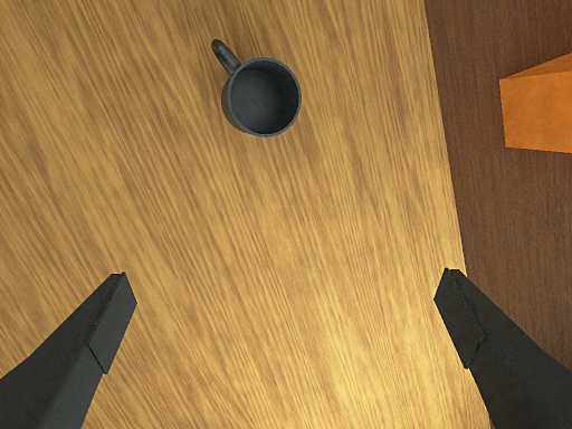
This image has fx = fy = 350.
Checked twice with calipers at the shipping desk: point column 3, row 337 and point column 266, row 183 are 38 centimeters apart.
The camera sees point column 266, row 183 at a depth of 47 centimeters.
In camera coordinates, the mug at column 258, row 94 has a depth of 43 centimeters.
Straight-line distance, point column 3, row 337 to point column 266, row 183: 38 centimeters.
